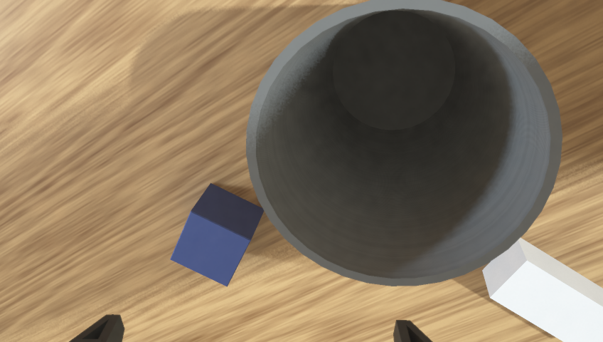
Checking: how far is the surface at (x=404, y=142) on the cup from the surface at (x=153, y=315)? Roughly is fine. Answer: approximately 20 cm
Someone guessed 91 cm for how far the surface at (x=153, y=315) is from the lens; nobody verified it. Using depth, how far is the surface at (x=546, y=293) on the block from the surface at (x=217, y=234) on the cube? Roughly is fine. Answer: approximately 16 cm
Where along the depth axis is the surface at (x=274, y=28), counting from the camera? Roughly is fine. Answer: approximately 25 cm
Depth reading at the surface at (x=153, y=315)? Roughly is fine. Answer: approximately 33 cm
